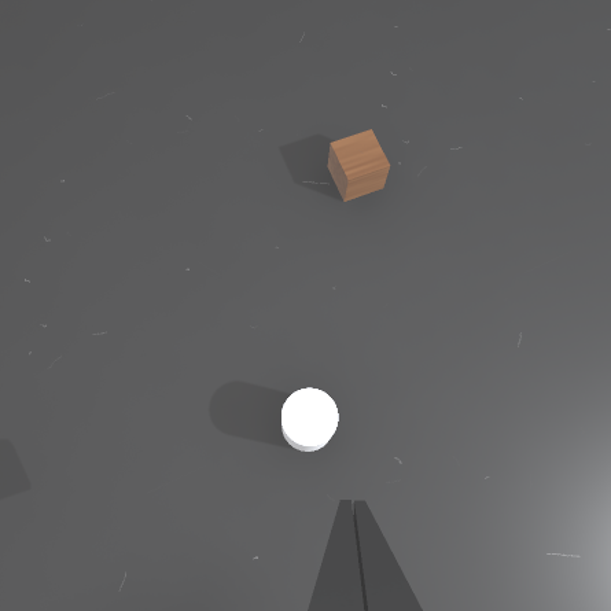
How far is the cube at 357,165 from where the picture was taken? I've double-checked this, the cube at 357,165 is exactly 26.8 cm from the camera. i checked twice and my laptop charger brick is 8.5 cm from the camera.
26.8 cm
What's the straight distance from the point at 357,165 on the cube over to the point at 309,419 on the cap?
approx. 11.4 cm
